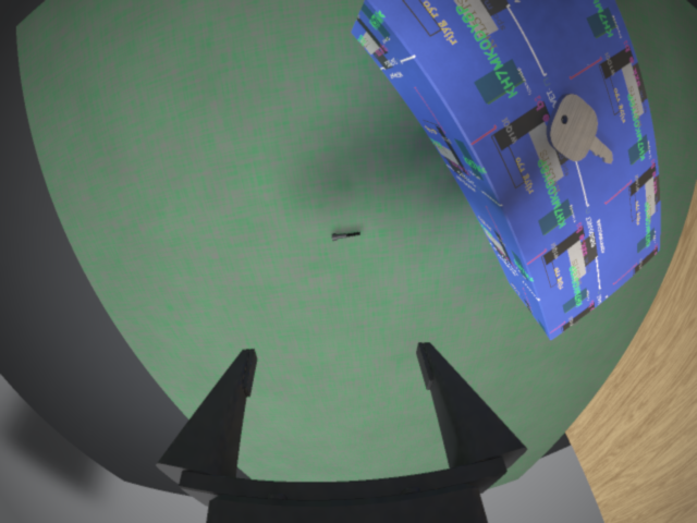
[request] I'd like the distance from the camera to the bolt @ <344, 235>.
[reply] Its depth is about 7.2 inches.
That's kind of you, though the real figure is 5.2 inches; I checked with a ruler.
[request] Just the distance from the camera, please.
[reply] The camera is 5.2 inches from the bolt @ <344, 235>.
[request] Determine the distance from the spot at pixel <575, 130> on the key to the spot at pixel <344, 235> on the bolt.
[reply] It comes to 3.9 inches.
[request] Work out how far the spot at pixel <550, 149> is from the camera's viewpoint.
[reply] That's 2.8 inches.
